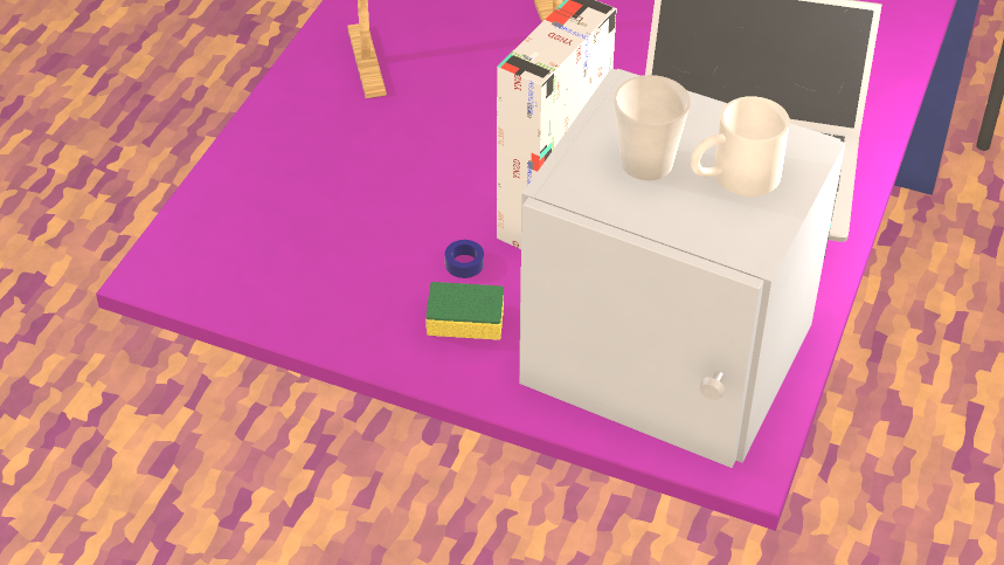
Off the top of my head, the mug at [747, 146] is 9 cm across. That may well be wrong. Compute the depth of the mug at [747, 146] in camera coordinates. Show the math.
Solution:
Physical span: about 7.7 cm
Endpoints: (719, 129), (782, 162)
Apparent span = sqrt((782 - 719)^2 + (162 - 129)^2) = 71 px
Focal length: about 1720 px
Distance = focal length * physical span / apparent span = 1720 * 7.7 / 71 = 186.5 cm
